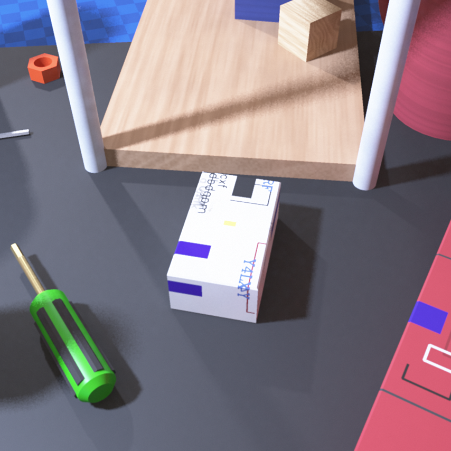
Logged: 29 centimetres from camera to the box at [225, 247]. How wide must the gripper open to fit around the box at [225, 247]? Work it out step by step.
Distance = 29.0 cm (as stated)
Endpoints: (180, 236), (269, 254)
Size in pixels = √((269 - 180)² + (254 - 236)²) = 91 px
Focal length ≈ 620 px
Real size = distance · size in pixels / focal length = 29.0 · 91 / 620 = 4.3 cm
